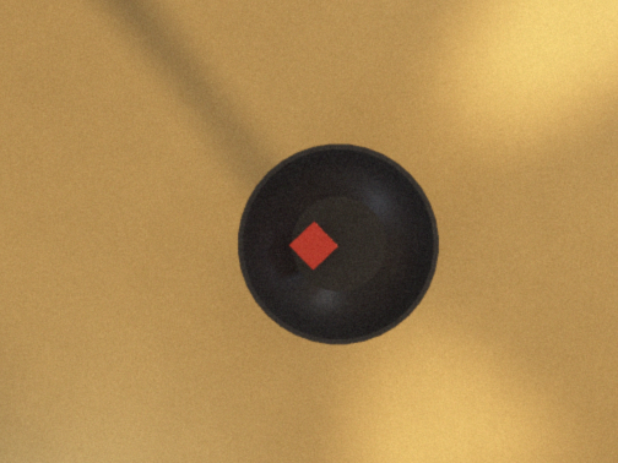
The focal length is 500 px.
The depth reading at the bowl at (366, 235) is 31.1 cm.
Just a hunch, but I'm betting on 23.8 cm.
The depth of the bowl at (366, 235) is 31.1 cm.
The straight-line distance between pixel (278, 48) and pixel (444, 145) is 12.1 cm.
